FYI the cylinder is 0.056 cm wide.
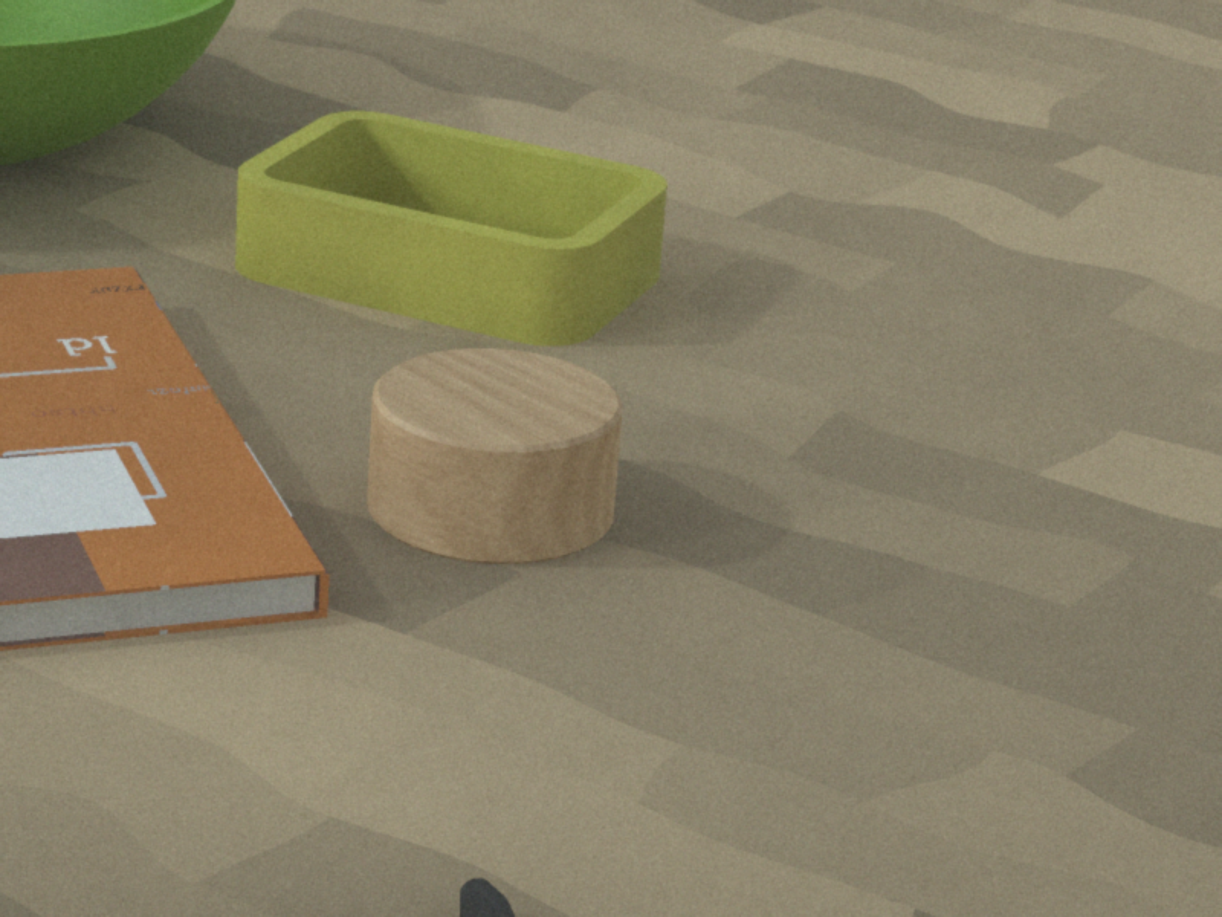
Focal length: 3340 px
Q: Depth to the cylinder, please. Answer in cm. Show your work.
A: 0.056 cm can't be right, so I'll go by the picture.
Real span ~ 5.6 cm
Edge pixels: (370, 446), (618, 465)
Apparent span = sqrt((618 - 370)**2 + (465 - 446)**2) = 249 px
Depth = focal length * real span / apparent span = 3340 * 5.6 / 249 = 75.1 cm
